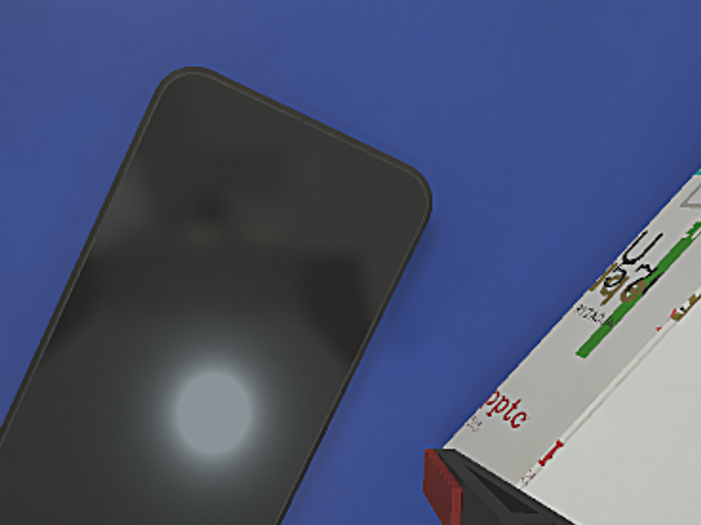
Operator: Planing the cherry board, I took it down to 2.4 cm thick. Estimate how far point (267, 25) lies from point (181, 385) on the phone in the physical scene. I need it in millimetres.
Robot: 85
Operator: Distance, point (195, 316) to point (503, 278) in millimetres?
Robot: 75
